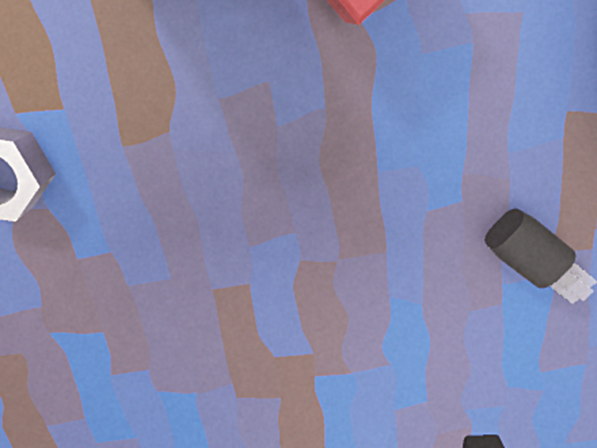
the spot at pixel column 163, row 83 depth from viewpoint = 162 mm
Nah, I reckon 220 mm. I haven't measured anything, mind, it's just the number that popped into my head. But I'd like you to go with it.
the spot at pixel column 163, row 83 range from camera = 162 mm
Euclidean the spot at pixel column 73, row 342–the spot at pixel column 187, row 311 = 46 mm
